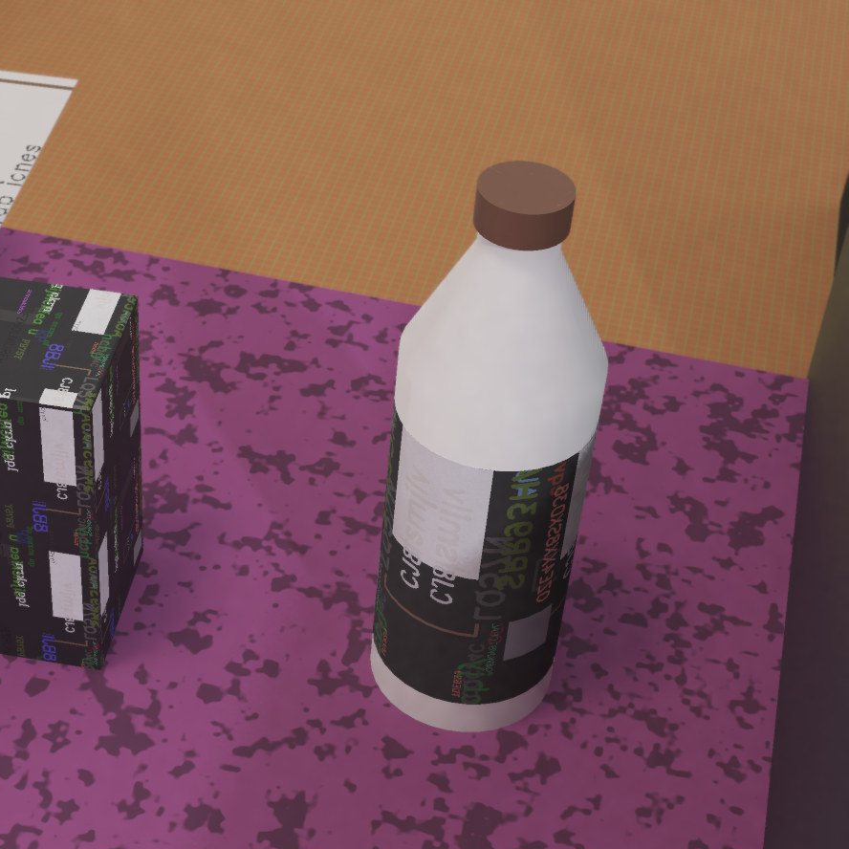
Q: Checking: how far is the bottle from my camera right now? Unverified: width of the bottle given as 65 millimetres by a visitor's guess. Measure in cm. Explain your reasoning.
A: True size ≈ 6.6 cm
Endpoints: (391, 428), (590, 464)
Apparent size = √((590 − 391)² + (464 − 428)²) = 202 px
Focal length ≈ 1850 px
Depth = focal length × true size ÷ apparent size = 1850 × 6.6 ÷ 202 = 60.4 cm
